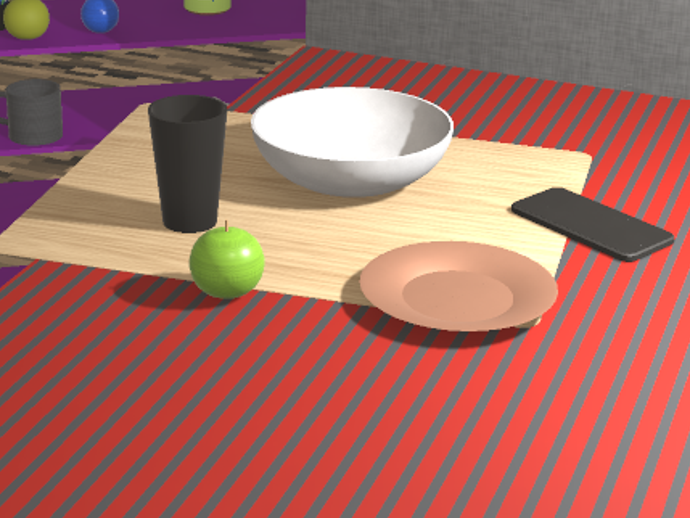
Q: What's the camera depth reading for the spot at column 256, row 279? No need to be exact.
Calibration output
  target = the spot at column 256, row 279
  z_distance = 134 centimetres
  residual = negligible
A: 134 centimetres, going by the figure you gave.
